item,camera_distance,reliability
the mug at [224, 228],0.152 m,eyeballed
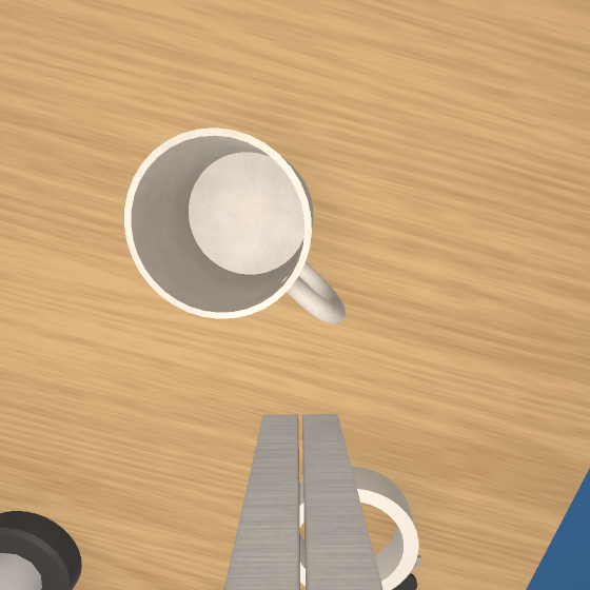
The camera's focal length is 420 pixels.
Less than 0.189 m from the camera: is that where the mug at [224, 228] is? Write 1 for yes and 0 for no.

0

